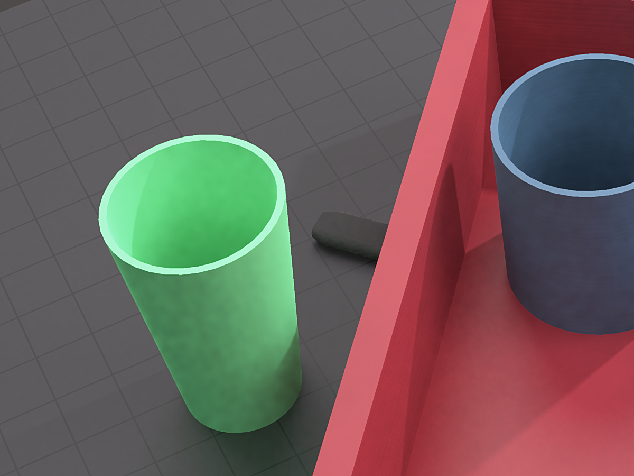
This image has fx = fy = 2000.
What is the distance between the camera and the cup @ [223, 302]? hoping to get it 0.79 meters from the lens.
0.754 meters
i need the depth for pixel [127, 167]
0.779 meters
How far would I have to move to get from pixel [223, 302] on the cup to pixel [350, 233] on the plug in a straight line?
0.139 meters
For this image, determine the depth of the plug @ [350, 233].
0.882 meters
